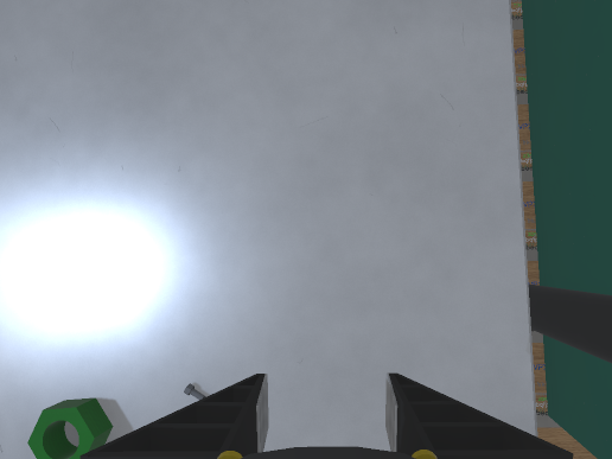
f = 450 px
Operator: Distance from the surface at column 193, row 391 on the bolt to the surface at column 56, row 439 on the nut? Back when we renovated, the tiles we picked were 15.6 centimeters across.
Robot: Roughly 9.5 centimeters.
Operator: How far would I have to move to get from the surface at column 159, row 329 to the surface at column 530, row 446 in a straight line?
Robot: Roughly 25.9 centimeters.
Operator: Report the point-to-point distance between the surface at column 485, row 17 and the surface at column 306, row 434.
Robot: Roughly 29.4 centimeters.
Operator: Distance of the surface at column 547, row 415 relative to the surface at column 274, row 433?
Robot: Roughly 99.3 centimeters.
